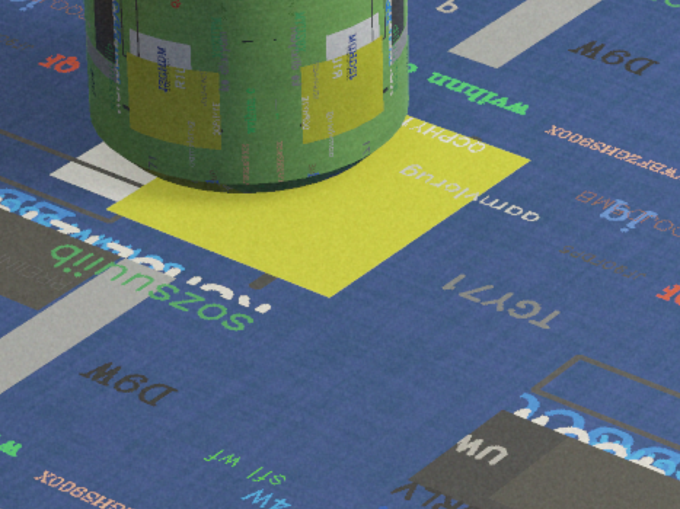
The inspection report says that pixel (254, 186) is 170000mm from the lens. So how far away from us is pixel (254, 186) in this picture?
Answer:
Roughly 1039mm. The 170000mm figure must have the wrong number or unit.
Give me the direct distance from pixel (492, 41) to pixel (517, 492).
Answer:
Approx. 198mm
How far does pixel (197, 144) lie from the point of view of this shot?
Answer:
Approx. 1033mm
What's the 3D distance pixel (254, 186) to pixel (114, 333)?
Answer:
Approx. 64mm
